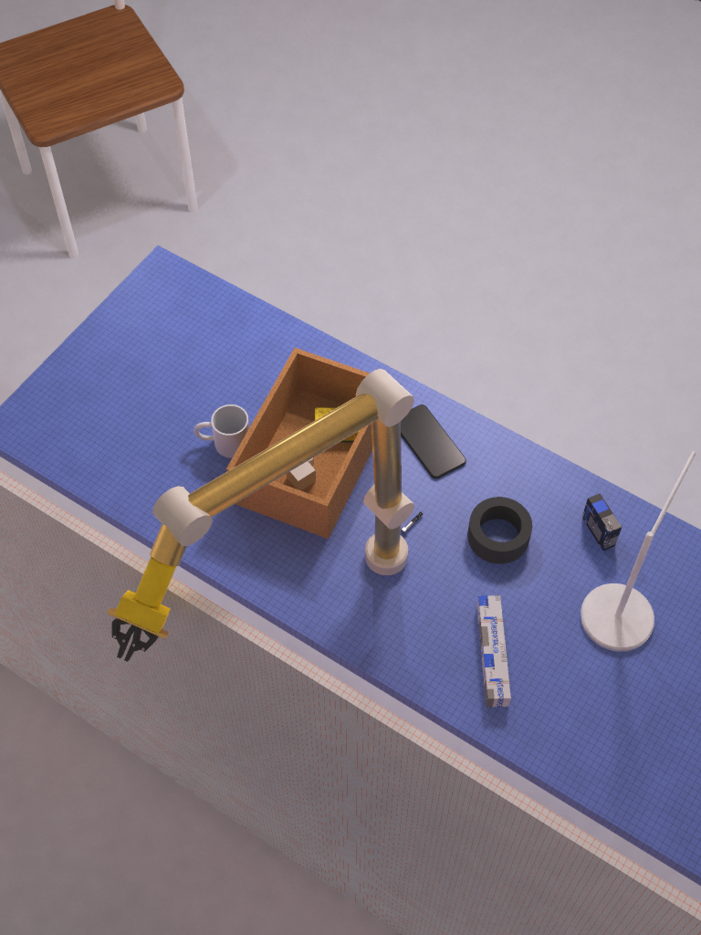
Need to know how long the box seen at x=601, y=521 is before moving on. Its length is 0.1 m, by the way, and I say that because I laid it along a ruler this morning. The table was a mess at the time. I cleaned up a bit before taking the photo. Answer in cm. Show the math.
True size ~ 10.0 cm (given)
Answer: 10.0 cm
